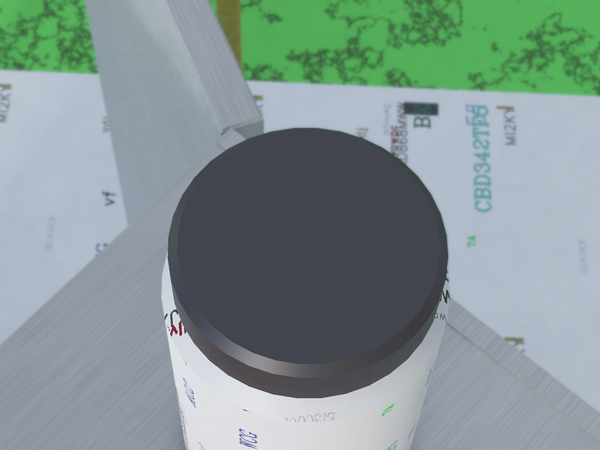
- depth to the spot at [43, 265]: 42 inches
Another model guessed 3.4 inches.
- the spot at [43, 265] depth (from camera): 42 inches
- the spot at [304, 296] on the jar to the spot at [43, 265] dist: 32.5 inches
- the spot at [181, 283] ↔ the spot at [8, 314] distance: 31.8 inches
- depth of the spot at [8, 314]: 41.2 inches
